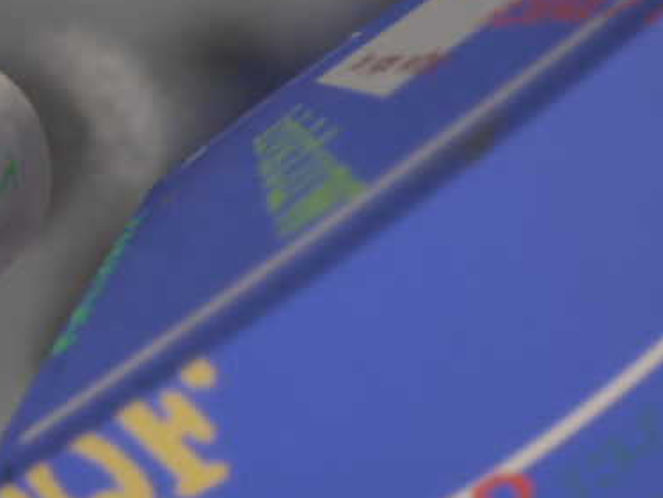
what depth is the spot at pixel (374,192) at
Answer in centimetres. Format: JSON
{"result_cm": 2.8}
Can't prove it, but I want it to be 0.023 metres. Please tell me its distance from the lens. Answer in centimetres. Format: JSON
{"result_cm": 2.8}
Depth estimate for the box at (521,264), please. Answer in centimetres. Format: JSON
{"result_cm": 2.8}
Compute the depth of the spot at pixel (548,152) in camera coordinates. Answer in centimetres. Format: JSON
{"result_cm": 2.6}
